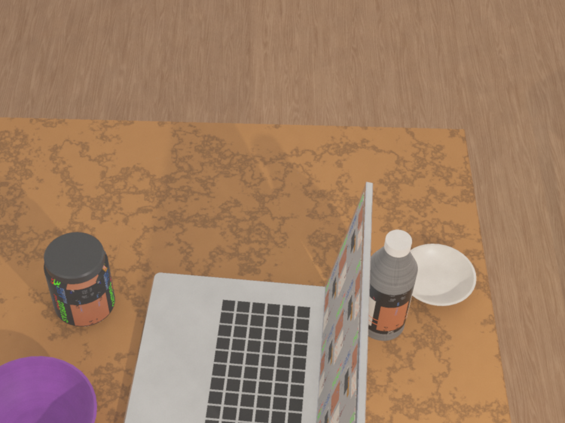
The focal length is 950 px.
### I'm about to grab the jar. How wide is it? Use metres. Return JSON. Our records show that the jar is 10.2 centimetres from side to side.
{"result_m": 0.102}

